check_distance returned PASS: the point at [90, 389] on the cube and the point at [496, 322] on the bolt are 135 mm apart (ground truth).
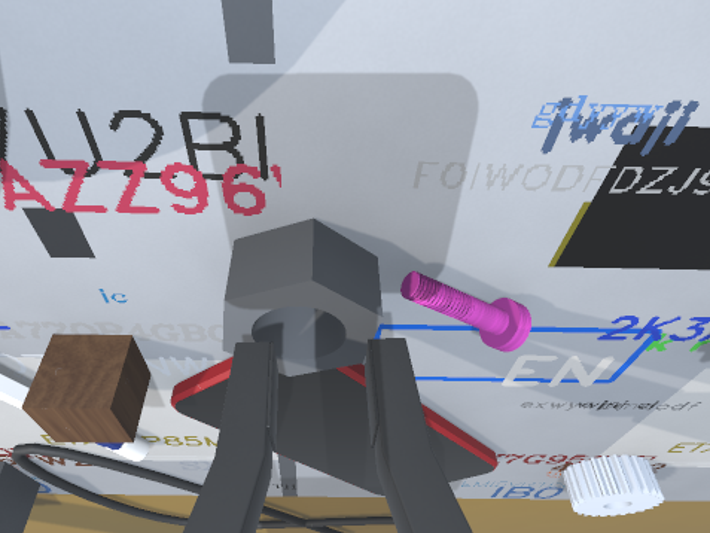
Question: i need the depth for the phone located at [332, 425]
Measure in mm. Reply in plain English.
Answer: The distance between the lens and the phone located at [332, 425] is 217 mm.

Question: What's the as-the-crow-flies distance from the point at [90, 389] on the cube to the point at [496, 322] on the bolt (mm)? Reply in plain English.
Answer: Taking depth into account, the point at [90, 389] on the cube and the point at [496, 322] on the bolt are 135 mm apart.

